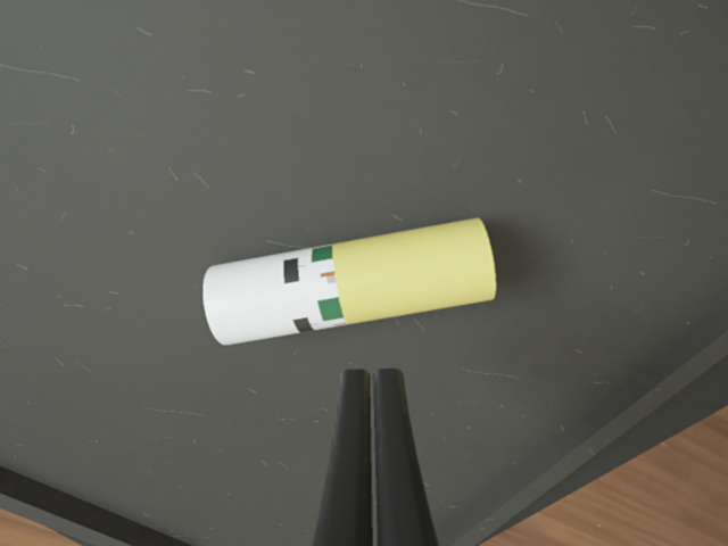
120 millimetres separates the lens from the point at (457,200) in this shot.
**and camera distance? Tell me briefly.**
It's 120 millimetres away.

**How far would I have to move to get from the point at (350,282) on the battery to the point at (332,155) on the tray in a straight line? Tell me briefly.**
31 millimetres

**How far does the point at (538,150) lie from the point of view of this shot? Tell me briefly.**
The camera is 115 millimetres from the point at (538,150).

